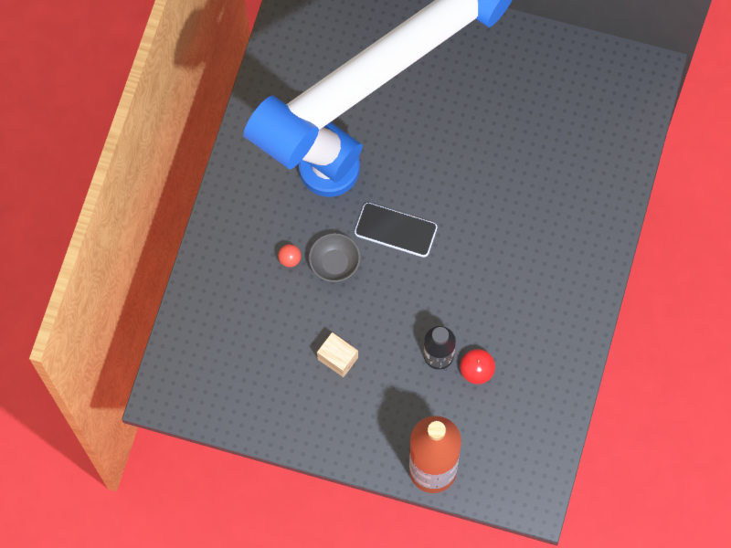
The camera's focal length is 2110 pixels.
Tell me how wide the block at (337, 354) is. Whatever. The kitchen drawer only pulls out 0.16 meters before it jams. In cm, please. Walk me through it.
Distance from the camera ≈ 389.0 cm
Endpoints: (323, 344), (351, 364)
Span in the image = sqrt((351 - 323)^2 + (364 - 344)^2) = 34 px
True span = distance from the camera * span in the image / focal length = 389.0 * 34 / 2110 = 6.3 cm
